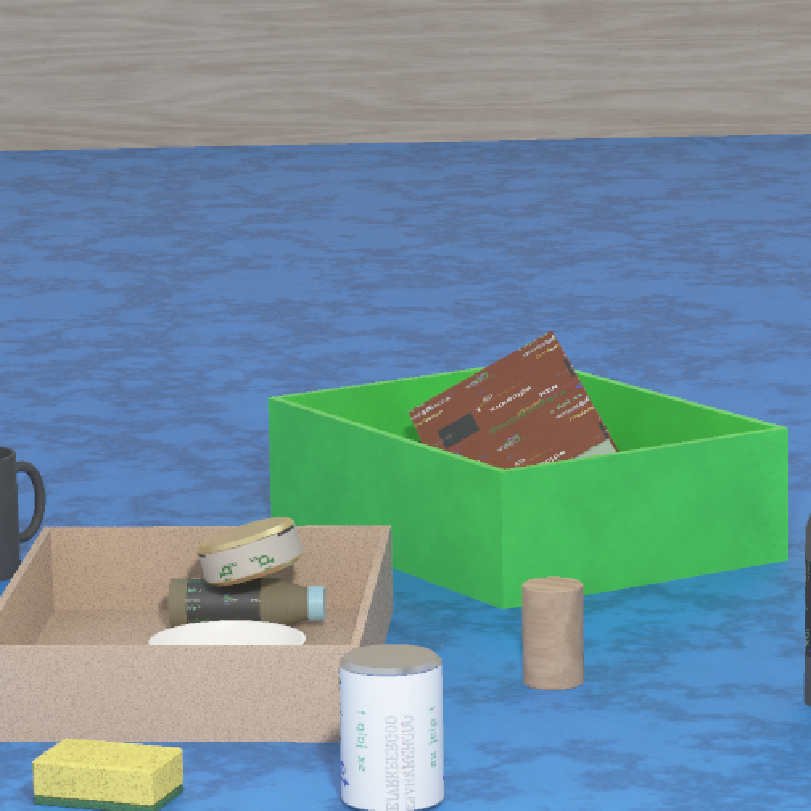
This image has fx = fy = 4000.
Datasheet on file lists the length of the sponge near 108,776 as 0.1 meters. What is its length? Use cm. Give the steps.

True span = 10.0 cm (your figure)
Answer: 10.0 cm
